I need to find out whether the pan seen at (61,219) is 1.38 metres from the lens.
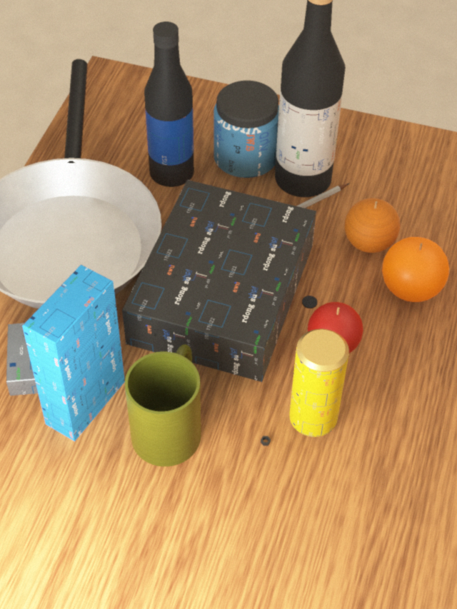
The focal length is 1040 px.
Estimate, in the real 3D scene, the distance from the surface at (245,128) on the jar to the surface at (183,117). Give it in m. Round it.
0.08 metres
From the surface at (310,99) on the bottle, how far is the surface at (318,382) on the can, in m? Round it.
0.37 metres
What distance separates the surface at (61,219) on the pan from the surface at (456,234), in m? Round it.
0.51 metres
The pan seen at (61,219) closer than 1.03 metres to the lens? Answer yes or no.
no
